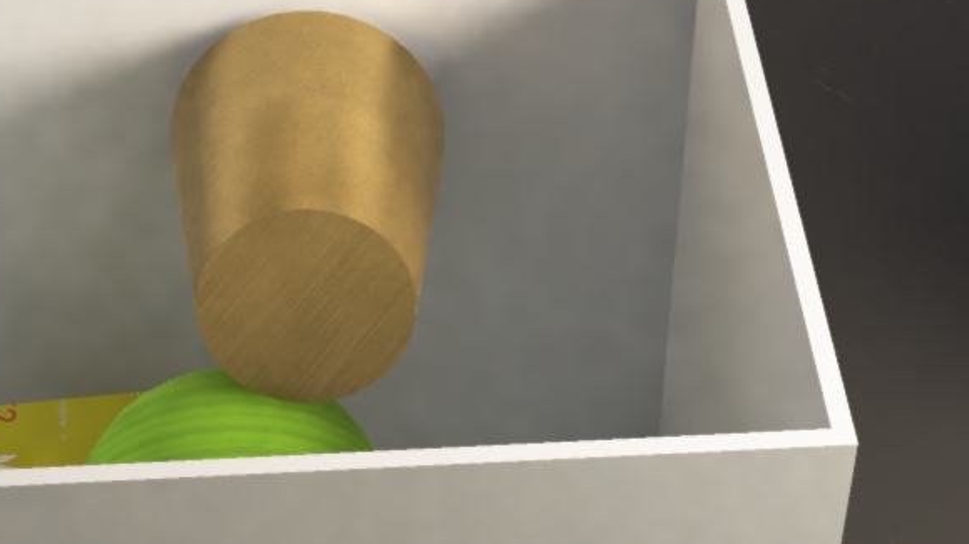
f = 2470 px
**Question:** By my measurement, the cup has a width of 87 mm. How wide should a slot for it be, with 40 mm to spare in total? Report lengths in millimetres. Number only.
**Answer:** 127

